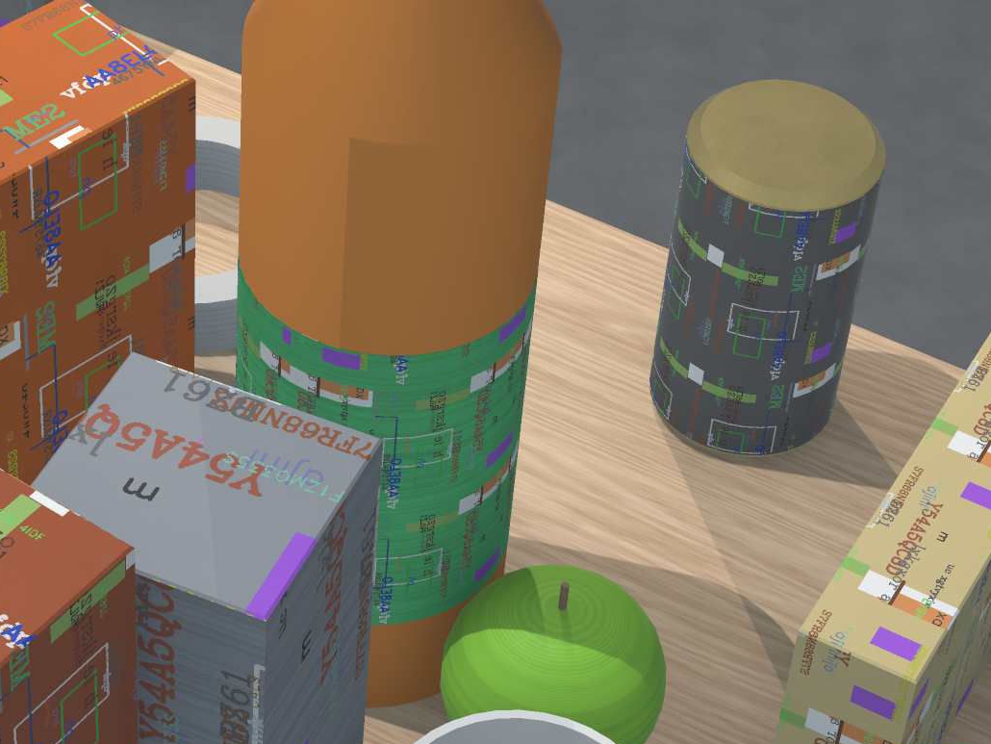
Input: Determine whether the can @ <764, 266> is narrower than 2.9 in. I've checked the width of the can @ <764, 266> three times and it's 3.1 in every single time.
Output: no
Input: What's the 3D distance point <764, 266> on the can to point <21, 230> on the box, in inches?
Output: 11.7
